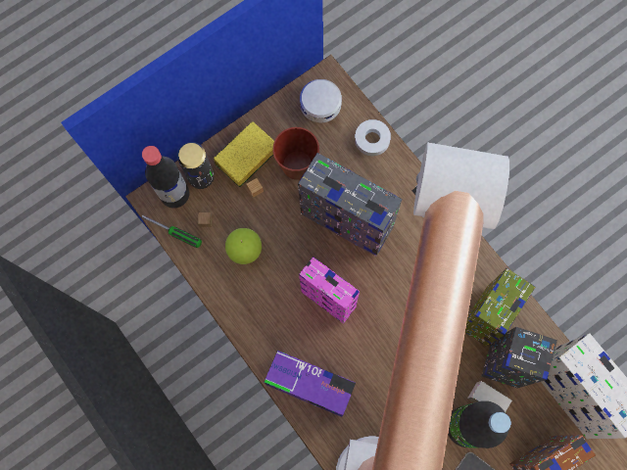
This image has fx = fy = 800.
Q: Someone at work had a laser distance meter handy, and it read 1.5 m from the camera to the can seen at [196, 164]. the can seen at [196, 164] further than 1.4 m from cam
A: yes
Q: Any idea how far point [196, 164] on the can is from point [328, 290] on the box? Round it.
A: about 0.3 m
